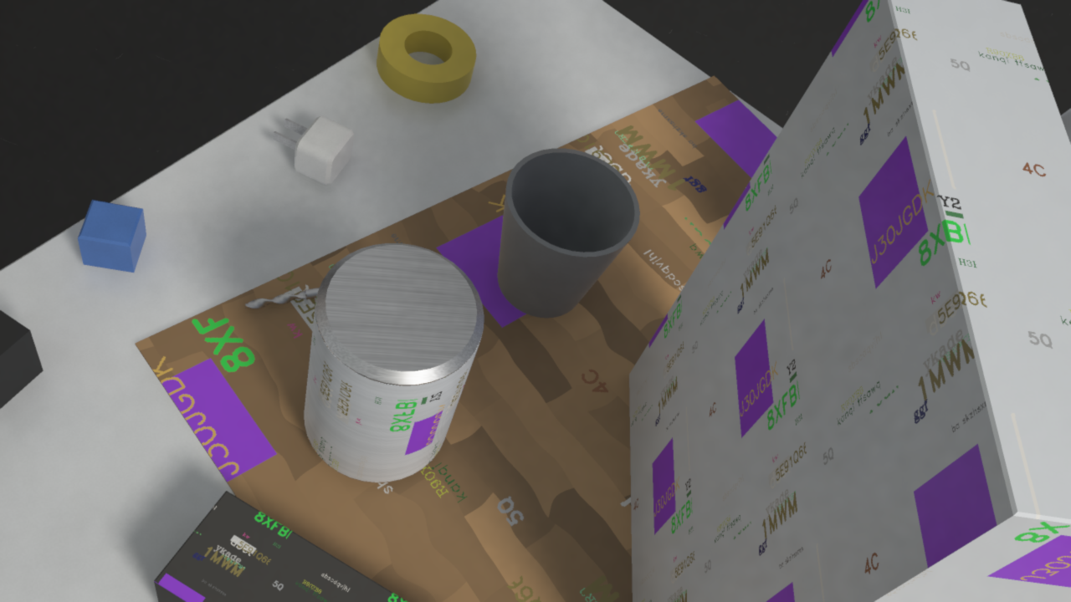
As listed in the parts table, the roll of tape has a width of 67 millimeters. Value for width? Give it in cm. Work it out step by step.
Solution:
Actual size ≈ 6.7 cm (as stated)
There's nothing to calculate: the width is 6.7 cm.
